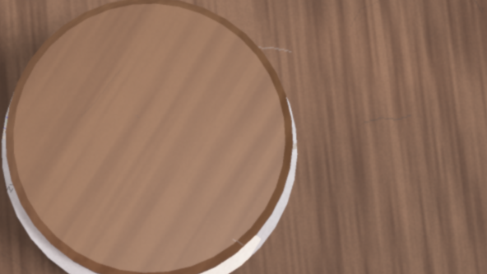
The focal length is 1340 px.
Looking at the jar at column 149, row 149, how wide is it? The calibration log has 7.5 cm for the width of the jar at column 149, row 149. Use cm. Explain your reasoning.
Physical size ~ 7.5 cm (from the question)
No estimate is needed, so the answer is 7.5 cm.
